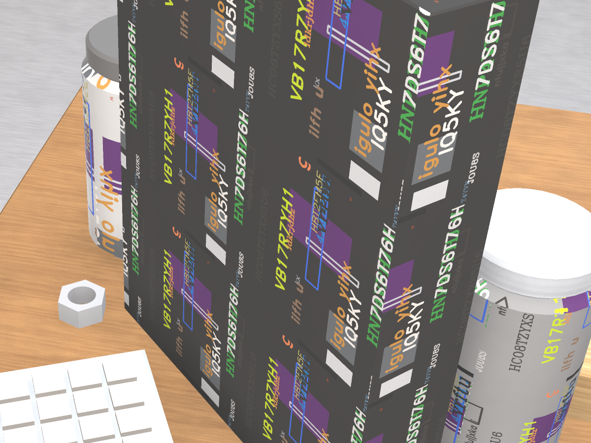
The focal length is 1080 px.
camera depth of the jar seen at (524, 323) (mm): 486
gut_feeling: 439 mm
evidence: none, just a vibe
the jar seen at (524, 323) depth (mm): 486
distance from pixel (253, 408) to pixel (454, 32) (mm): 255
